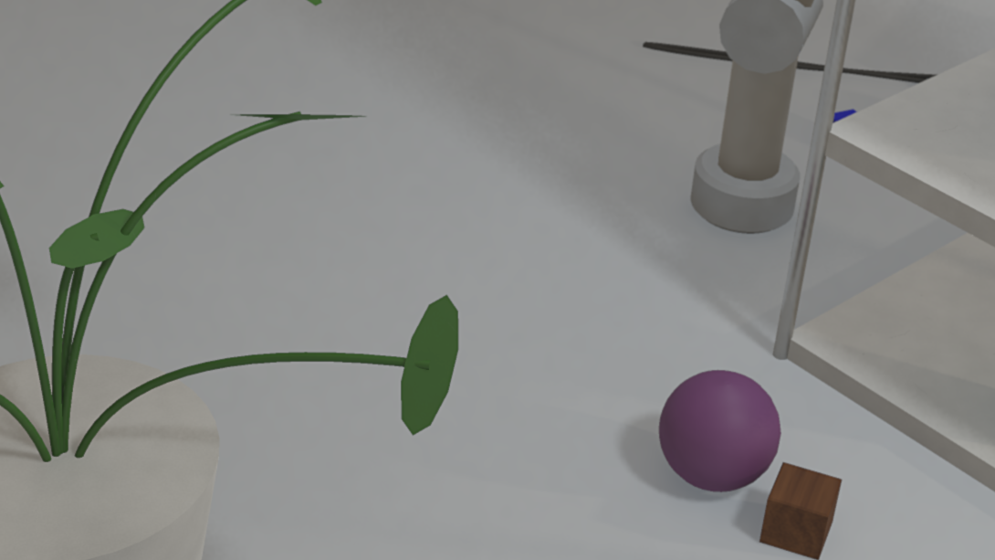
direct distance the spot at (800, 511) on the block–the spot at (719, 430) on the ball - 5.9 cm.
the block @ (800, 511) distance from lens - 91.1 cm.
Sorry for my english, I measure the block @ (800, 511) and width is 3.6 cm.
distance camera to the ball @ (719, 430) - 94.4 cm.
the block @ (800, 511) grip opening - 3.6 cm.
